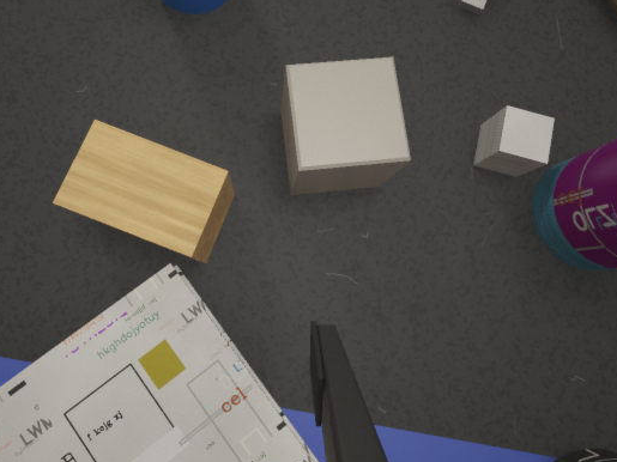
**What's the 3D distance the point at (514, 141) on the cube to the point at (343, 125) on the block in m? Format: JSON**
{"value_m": 0.084}

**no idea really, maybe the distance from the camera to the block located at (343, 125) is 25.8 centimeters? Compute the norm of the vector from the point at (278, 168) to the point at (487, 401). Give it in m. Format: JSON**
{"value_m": 0.142}

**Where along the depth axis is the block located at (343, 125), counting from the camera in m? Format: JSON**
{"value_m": 0.156}

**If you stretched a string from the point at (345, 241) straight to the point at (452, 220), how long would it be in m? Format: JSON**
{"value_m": 0.053}

